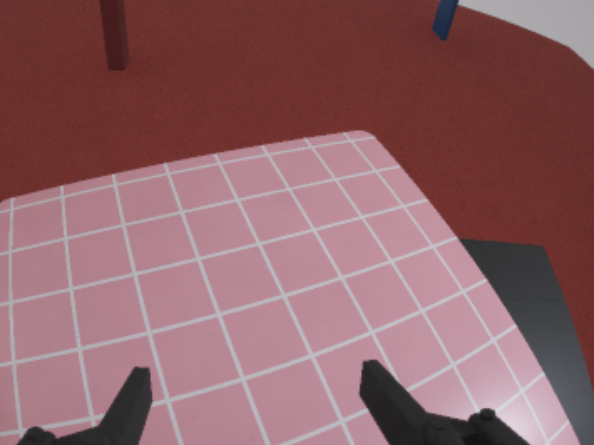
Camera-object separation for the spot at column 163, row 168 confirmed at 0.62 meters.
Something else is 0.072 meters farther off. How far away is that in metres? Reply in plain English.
Going by the figure you gave, it's 0.692 meters.

